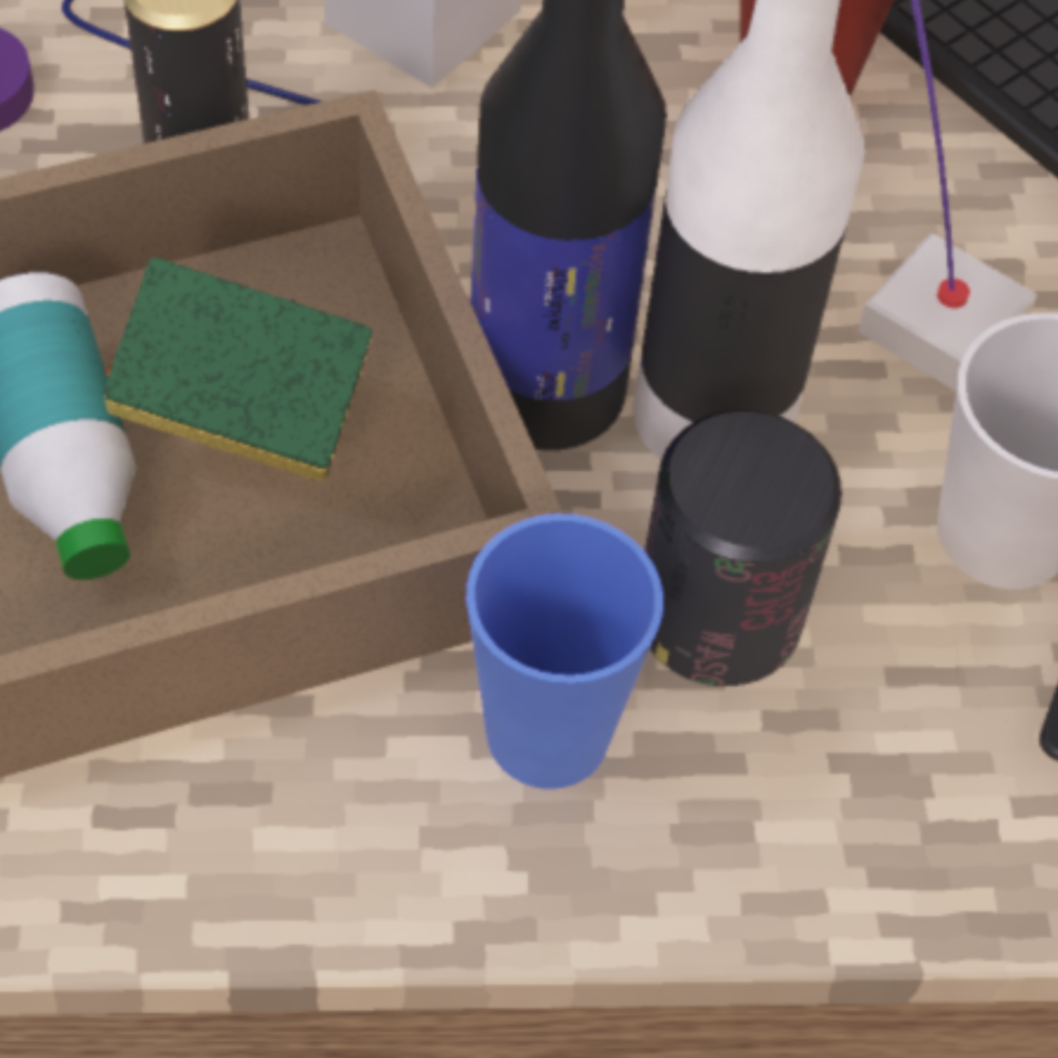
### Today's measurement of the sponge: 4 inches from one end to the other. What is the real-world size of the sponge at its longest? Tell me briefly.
The overall length of the sponge works out to 4 inches.

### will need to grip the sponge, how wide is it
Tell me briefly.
The width across the sponge works out to 2.8 inches.

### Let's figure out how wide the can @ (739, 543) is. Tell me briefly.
Width-wise, the can @ (739, 543) comes in at 2.8 inches.

